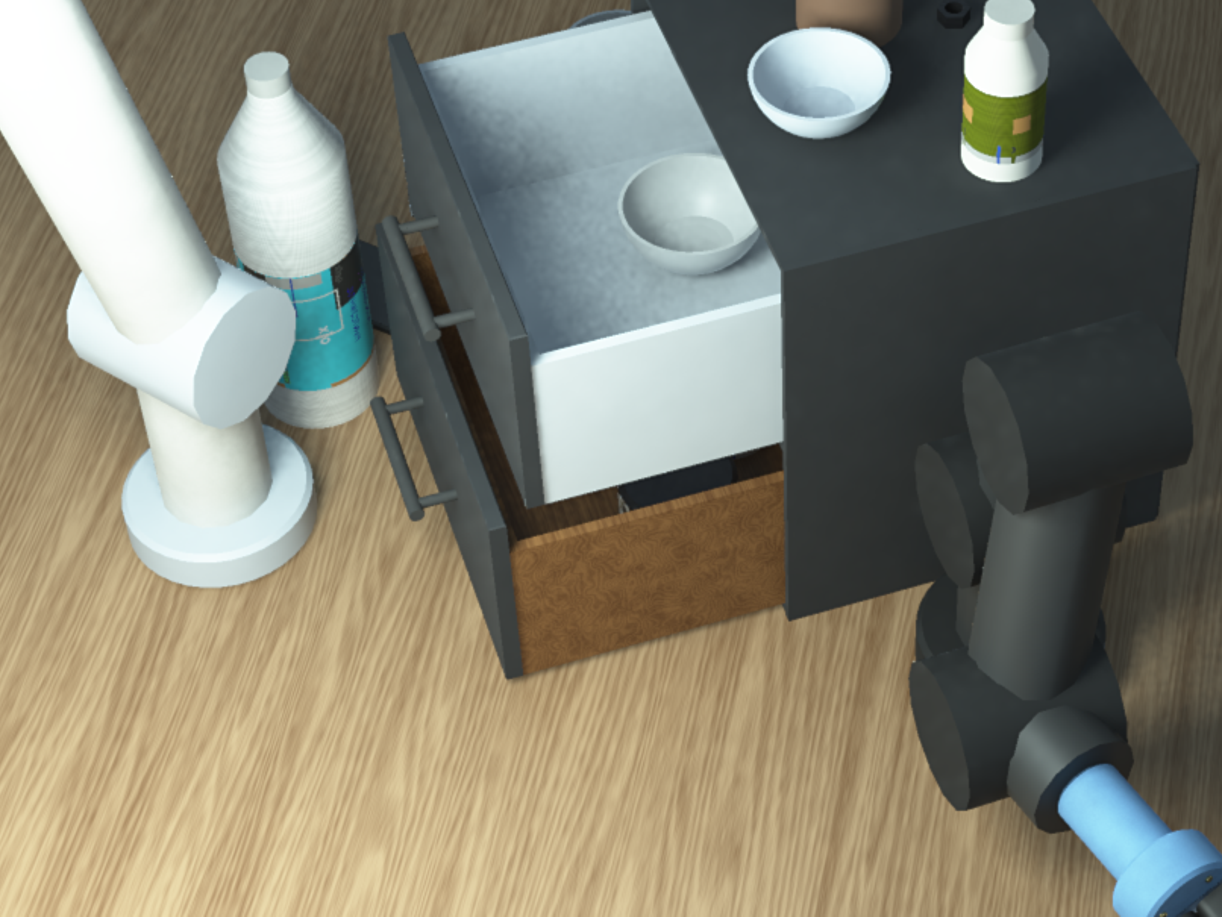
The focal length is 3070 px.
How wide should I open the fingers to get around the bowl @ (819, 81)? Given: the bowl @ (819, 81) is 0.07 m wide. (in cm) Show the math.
Physical span = 7.0 cm, as given
So the width is 7.0 cm.
